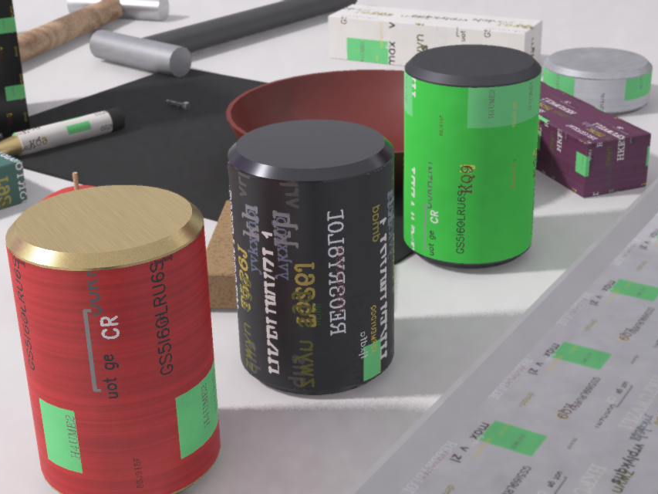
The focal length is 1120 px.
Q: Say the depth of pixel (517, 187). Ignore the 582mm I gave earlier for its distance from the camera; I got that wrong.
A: About 608mm from the camera.
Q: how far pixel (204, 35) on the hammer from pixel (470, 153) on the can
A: I'd say 531mm.
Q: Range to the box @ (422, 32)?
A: Approximately 997mm.
